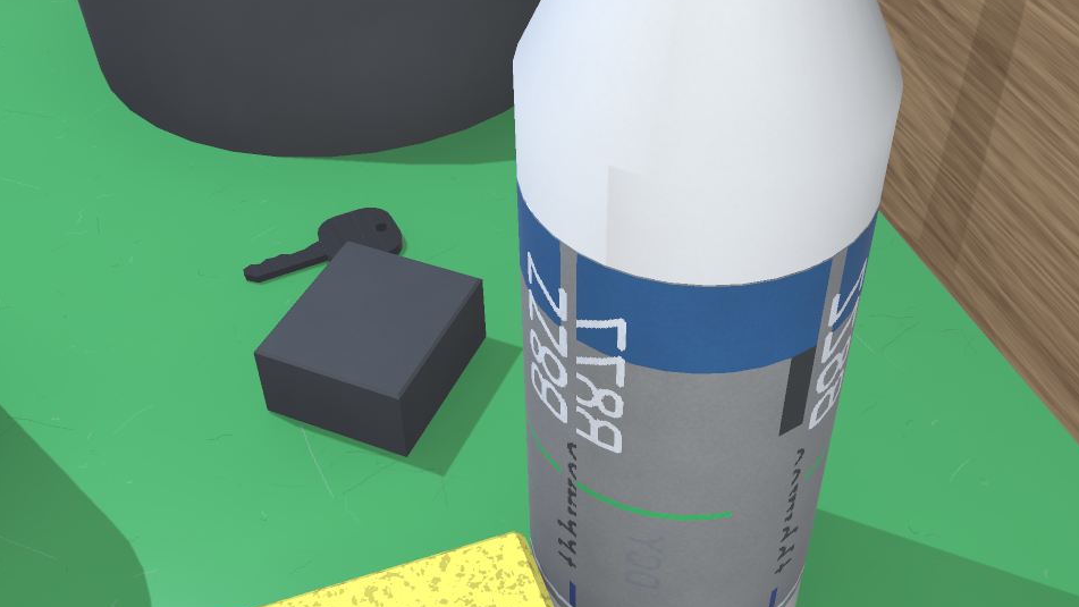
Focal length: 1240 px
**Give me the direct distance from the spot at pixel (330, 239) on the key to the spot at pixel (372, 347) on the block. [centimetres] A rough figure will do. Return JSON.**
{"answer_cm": 7}

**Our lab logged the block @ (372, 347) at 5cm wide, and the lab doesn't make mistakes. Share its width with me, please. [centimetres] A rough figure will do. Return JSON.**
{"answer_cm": 5}

